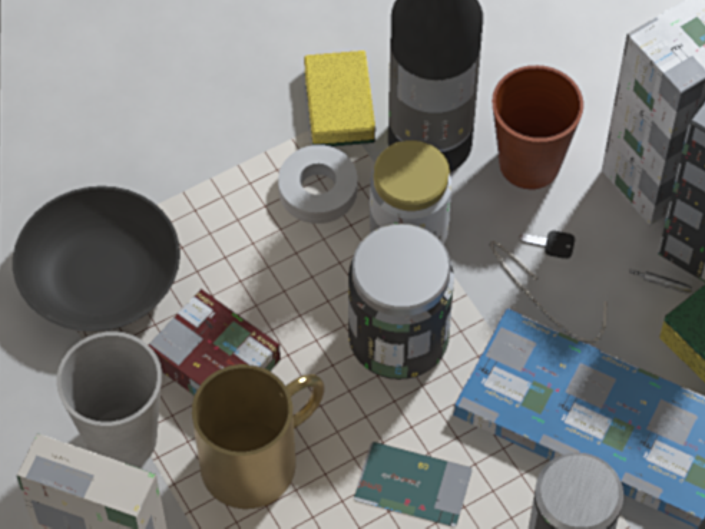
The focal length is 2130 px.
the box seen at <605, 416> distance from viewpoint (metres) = 1.7
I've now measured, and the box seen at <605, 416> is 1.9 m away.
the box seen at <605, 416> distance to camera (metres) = 1.9
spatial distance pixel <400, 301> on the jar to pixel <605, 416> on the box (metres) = 0.2
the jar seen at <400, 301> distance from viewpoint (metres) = 1.8
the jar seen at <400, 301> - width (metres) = 0.1
